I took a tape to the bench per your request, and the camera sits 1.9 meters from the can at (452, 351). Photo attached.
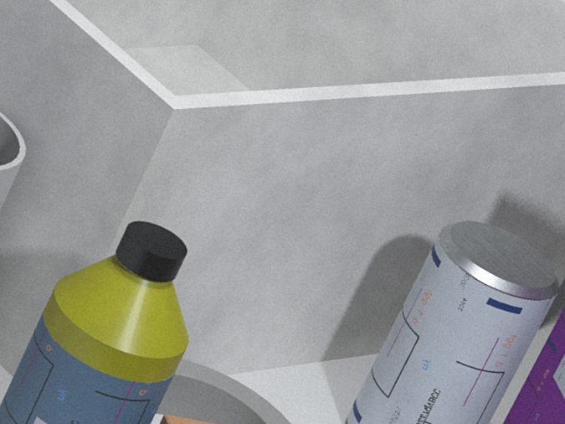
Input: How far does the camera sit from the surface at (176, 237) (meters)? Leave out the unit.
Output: 1.74
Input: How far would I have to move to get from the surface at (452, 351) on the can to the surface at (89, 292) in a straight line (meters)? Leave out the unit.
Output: 0.24
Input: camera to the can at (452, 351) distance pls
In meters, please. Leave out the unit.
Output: 1.9
